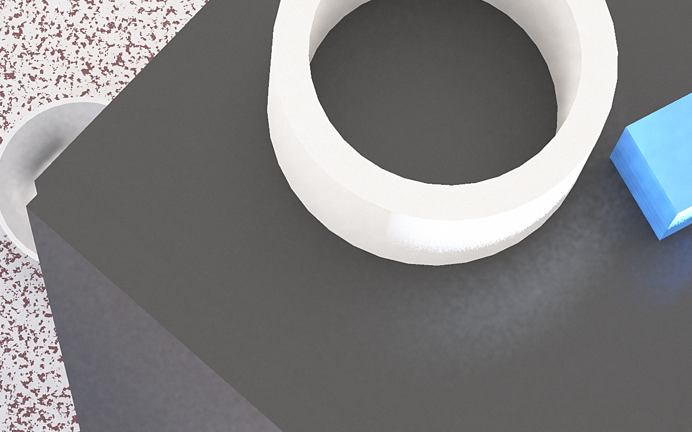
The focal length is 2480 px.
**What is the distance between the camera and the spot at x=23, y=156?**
Approx. 1.305 m

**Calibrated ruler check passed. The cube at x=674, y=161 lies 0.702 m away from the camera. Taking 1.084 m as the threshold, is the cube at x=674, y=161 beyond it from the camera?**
No

